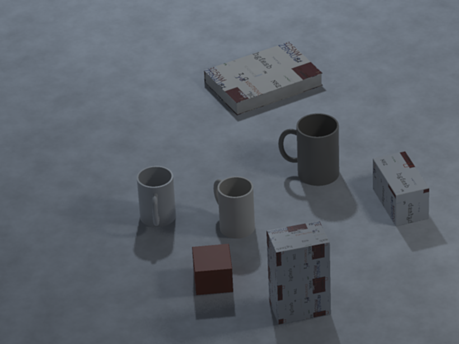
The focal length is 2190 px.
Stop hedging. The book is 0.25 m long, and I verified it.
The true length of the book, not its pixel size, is 0.25 m.
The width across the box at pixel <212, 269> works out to 0.08 m.
